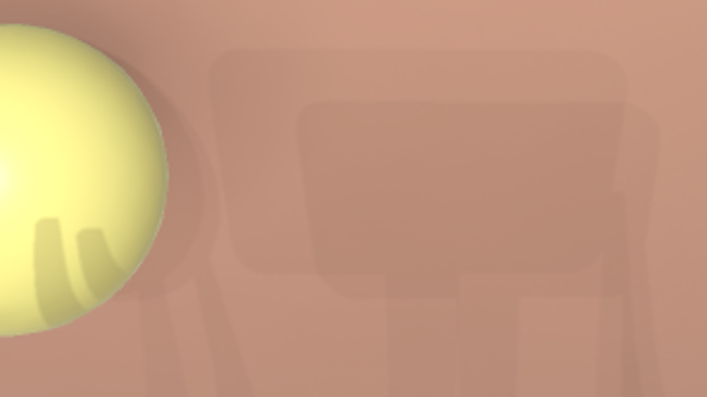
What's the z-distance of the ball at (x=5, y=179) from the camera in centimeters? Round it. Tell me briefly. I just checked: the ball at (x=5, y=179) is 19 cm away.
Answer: That's given as 19 cm.
